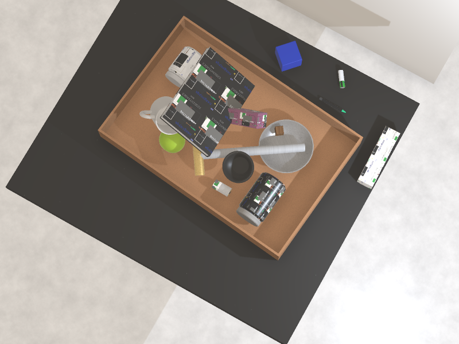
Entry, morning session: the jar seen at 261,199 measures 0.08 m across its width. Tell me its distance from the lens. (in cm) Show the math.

Actual span: about 8.0 cm (from the question)
Opposite edges: (249, 190), (272, 207)
Span in the image = sqrt((272 - 249)^2 + (207 - 190)^2) = 29 px
Focal length: about 1250 px
Depth = focal length * actual span / span in the image = 1250 * 8.0 / 29 = 344.8 cm
